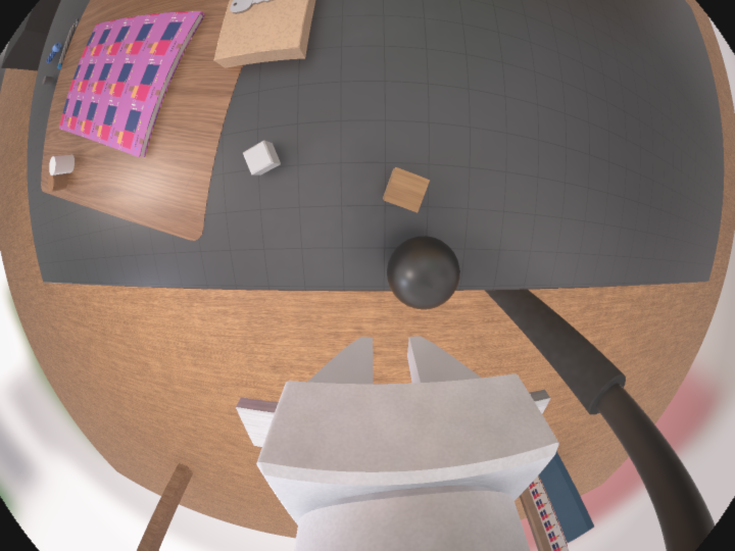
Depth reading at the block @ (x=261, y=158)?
about 7.1 inches
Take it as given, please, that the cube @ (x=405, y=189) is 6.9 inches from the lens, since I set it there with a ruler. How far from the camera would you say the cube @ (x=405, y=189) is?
6.9 inches
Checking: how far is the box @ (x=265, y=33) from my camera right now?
about 5.2 inches
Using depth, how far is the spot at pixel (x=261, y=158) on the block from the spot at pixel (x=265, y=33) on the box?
about 4.2 inches
